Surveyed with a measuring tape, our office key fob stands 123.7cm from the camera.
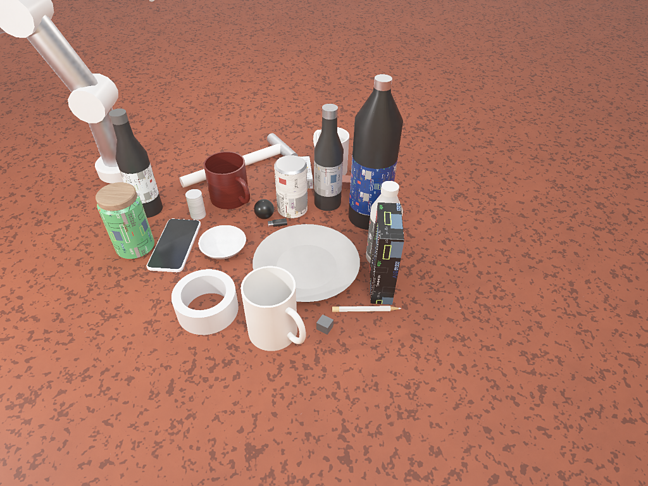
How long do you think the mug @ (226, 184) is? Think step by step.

Depth ≈ 101.4 cm
Opposite edges: (222, 152), (231, 208)
Apparent size = √((231 − 222)² + (208 − 152)²) = 57 px
Focal length ≈ 460 px
True size = depth × apparent size ÷ focal length = 101.4 × 57 ÷ 460 = 12.6 cm
